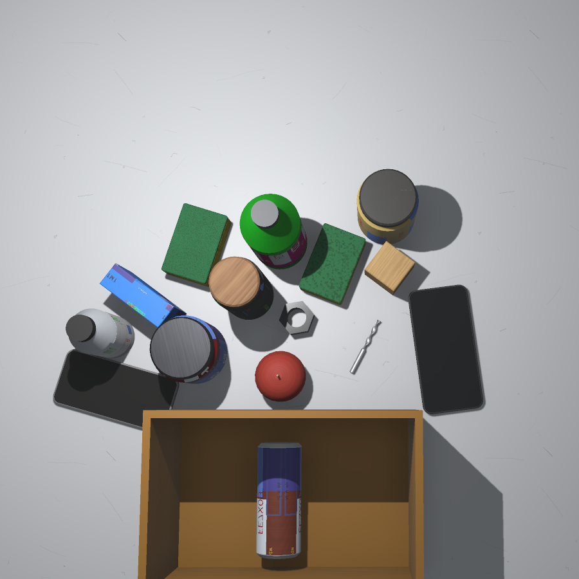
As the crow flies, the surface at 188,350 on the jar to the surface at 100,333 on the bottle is 100 millimeters.
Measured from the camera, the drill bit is 1154 millimeters away.
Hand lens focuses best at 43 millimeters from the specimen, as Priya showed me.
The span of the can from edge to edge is 51 millimeters.
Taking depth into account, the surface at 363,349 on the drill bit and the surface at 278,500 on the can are 213 millimeters apart.
